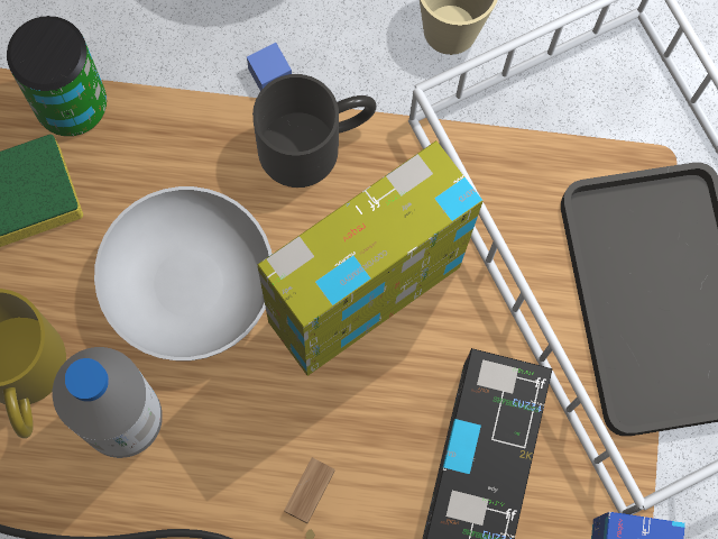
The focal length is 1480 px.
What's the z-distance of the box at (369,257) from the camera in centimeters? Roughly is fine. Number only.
109

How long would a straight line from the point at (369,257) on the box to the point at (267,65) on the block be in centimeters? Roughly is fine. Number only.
30

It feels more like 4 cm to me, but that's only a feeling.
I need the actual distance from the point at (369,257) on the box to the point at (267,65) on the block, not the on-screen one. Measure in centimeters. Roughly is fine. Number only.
30

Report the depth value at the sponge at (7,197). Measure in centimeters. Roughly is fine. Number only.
127

